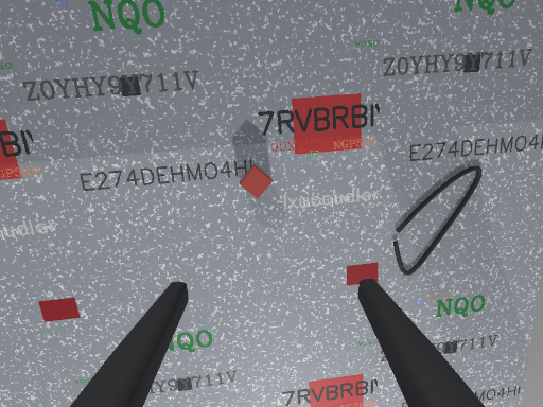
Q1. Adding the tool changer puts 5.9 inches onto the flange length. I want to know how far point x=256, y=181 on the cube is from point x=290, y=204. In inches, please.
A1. about 1.9 inches

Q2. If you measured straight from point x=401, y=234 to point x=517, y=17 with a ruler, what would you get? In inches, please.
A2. about 9.1 inches

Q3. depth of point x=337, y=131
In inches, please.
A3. about 10.9 inches

